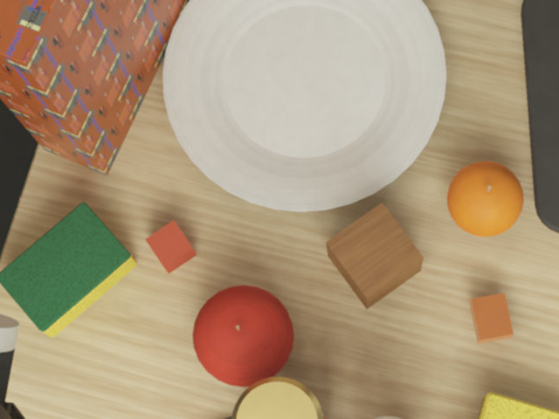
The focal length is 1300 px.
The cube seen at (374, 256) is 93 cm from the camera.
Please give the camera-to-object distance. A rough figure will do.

93 cm.

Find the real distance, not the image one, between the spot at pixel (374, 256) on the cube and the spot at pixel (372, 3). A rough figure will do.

21 cm.

